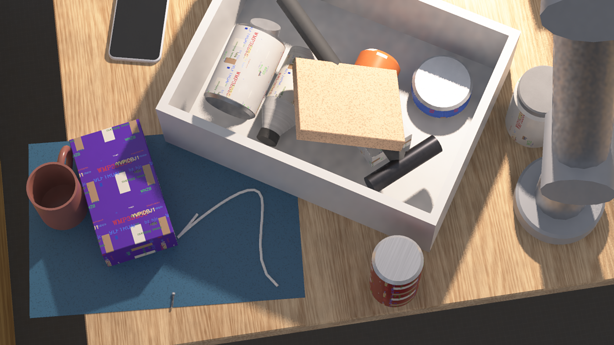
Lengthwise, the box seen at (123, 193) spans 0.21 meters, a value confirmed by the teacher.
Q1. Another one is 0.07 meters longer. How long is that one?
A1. Going by the figure you gave, it's 0.28 meters.

